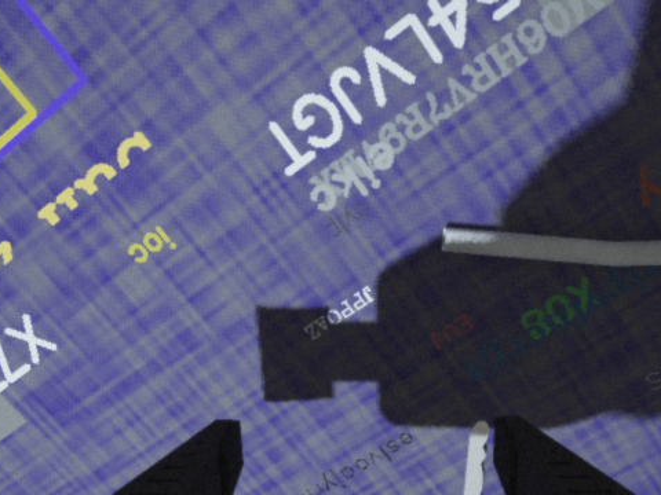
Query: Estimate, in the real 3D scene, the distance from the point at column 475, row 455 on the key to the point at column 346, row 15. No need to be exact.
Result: 13 cm.
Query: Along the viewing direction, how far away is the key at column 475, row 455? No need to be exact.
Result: 16 cm.
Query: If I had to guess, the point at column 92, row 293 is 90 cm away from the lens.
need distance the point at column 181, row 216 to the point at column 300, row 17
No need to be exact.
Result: 6 cm.
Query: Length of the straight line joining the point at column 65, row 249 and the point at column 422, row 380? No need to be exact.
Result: 12 cm.
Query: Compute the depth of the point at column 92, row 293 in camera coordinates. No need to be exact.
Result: 16 cm.
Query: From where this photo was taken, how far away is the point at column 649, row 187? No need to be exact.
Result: 14 cm.
